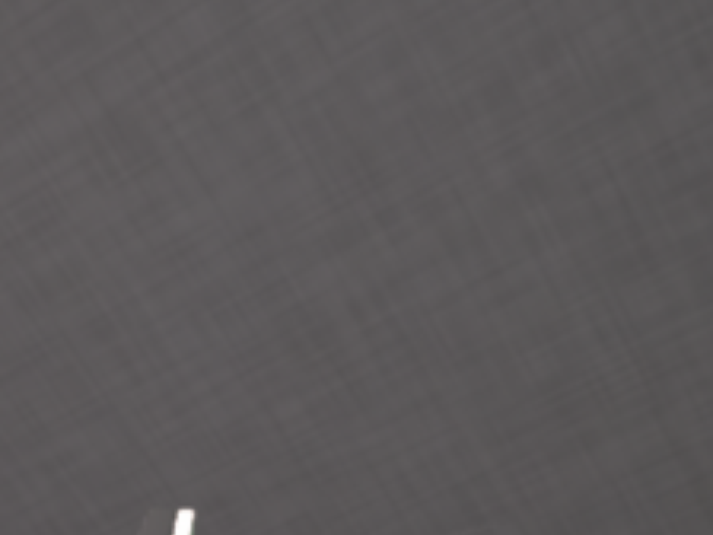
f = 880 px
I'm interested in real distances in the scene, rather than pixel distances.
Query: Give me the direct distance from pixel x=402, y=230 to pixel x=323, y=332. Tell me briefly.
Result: Approximately 2.4 centimeters.
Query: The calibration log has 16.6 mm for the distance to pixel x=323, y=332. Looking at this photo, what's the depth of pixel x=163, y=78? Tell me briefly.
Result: Somewhere near 15 centimeters.
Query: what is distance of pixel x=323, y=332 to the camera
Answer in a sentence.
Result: That 16.6 mm doesn't fit this picture. I'd estimate 16.6 centimeters.
